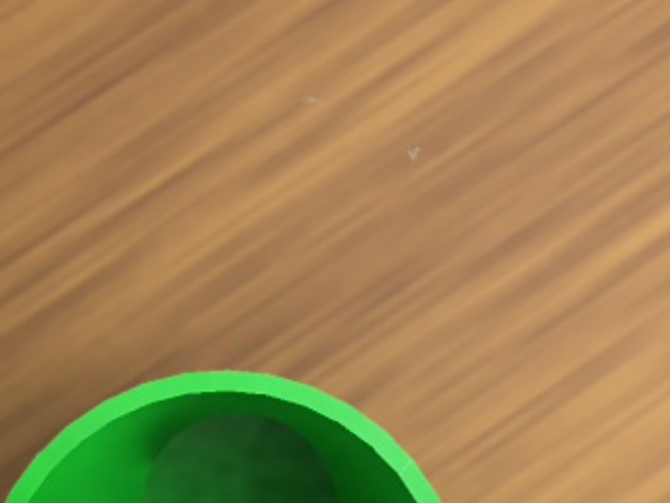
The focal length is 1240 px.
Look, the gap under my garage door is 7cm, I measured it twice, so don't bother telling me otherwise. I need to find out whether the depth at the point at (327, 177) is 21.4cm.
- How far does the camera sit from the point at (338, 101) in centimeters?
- 29.4cm
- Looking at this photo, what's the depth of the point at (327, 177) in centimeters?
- 29.3cm
